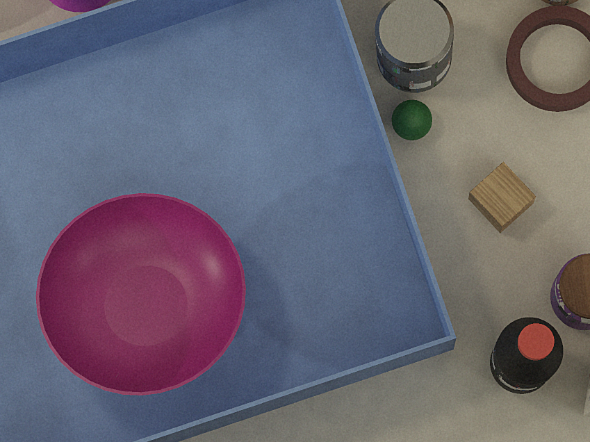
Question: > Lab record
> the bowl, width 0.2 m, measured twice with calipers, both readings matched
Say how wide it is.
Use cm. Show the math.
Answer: Real span = 20.0 cm (from the question)
There's nothing to calculate: the width is 20.0 cm.
